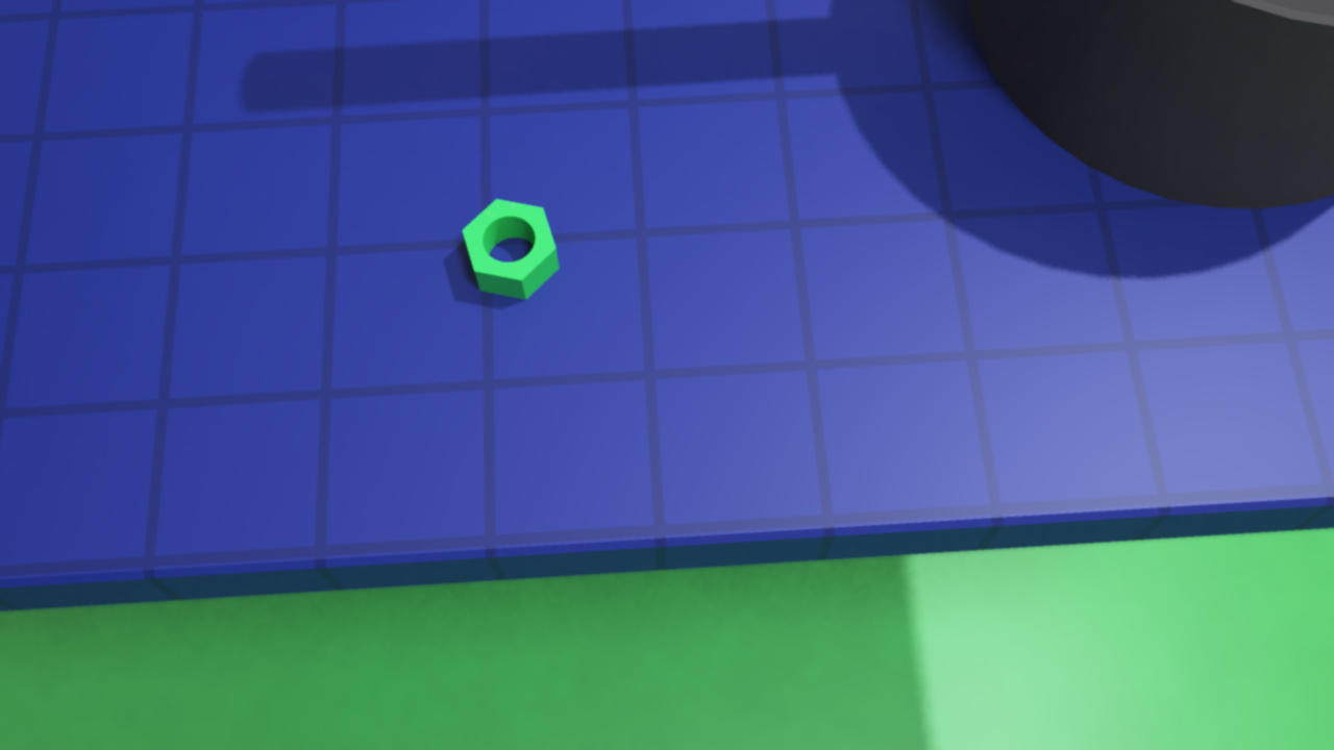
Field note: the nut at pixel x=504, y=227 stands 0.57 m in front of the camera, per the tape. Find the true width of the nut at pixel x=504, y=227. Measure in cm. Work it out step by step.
Distance from the camera = 57.0 cm, as given
Opposite edges: (472, 260), (551, 237)
Size in pixels = sqrt((551 - 472)^2 + (260 - 237)^2) = 82 px
Focal length: about 1370 px
Actual size = distance from the camera * size in pixels / focal length = 57.0 * 82 / 1370 = 3.4 cm
